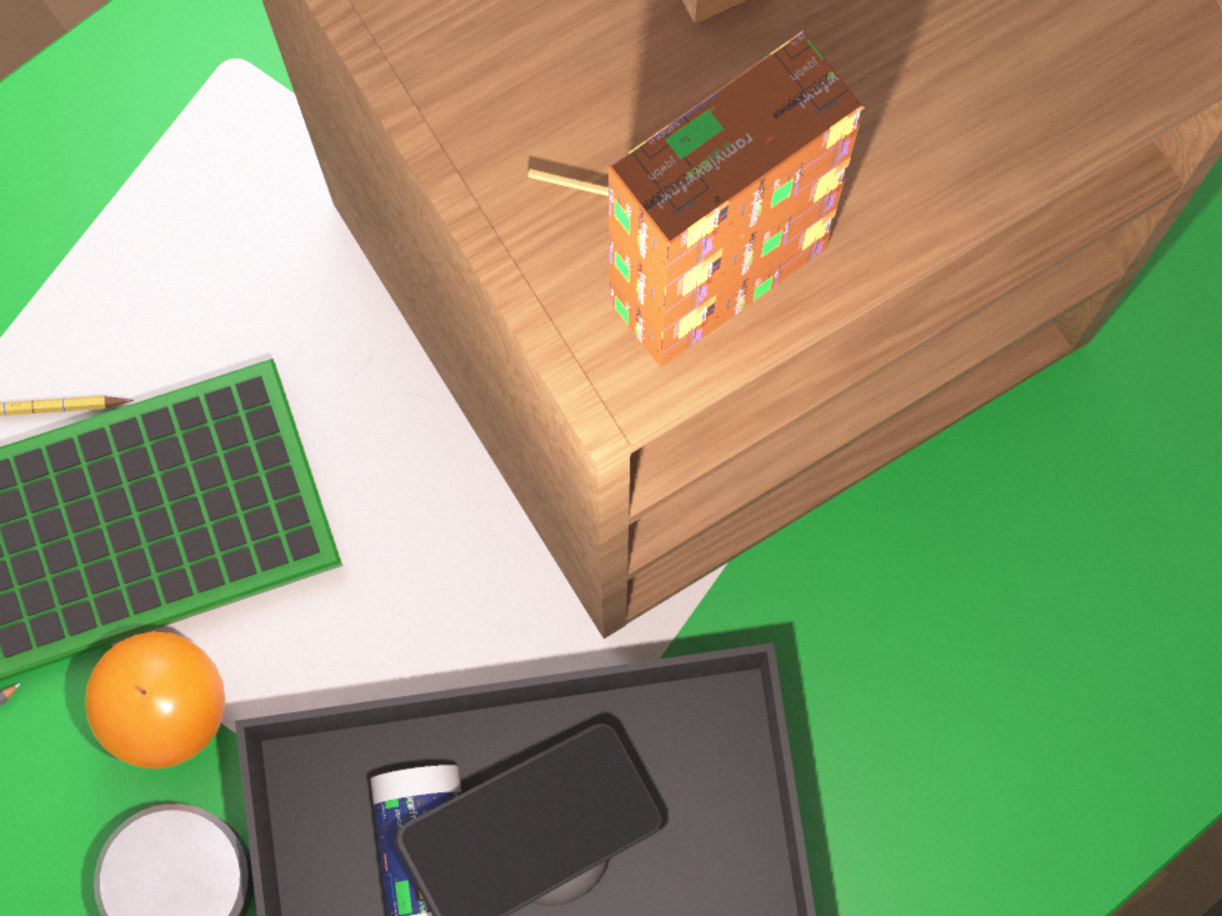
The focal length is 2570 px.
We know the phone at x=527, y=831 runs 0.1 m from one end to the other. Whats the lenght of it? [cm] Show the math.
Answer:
Actual size = 10.0 cm (as stated)
There's nothing to calculate: the length is 10.0 cm.
